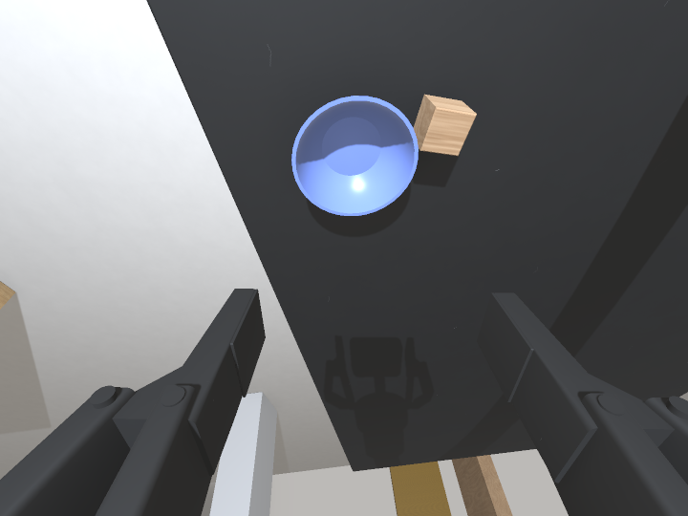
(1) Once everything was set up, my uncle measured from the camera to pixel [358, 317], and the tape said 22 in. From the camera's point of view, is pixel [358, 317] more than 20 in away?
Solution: Yes
